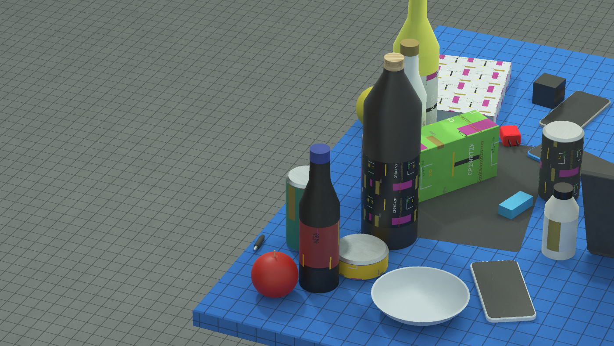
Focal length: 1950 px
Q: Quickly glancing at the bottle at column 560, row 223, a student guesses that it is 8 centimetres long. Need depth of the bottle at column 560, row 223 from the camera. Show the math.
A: Physical size ≈ 12.1 cm
Endpoints: (557, 259), (563, 182)
Size in the image = √((563 − 557)² + (259 − 182)²) = 77 px
Depth = focal length × physical size ÷ size in the image = 1950 × 12.1 ÷ 77 = 306.4 cm
